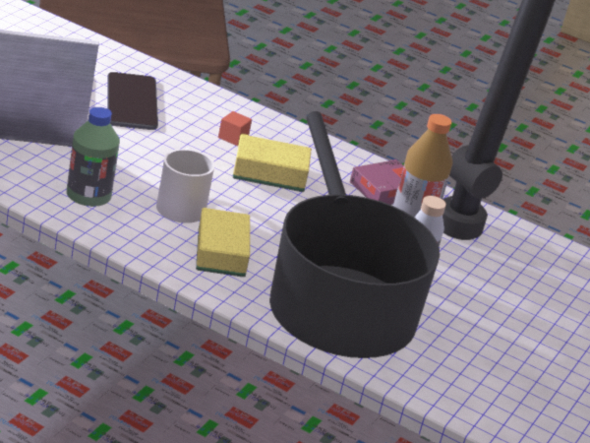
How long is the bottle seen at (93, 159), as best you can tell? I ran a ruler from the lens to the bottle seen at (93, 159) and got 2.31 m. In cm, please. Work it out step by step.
Distance from the camera = 231.0 cm (given)
Opposite edges: (87, 205), (101, 107)
Apparent size = √((101 - 87)² + (205 - 107)²) = 99 px
Focal length ≈ 1570 px
Actual size = distance from the camera · apparent size / focal length = 231.0 · 99 / 1570 = 14.6 cm
